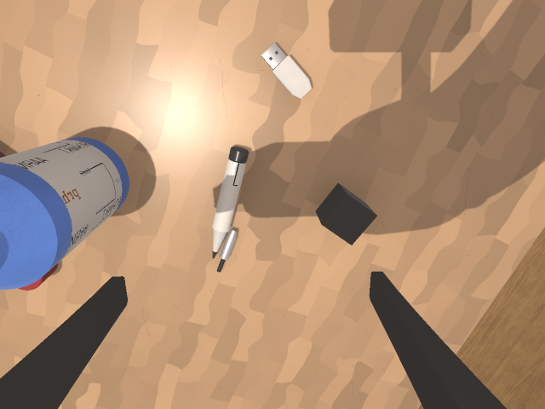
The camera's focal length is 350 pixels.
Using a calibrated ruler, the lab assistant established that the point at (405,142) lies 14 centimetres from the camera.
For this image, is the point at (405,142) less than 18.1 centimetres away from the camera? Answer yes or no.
yes

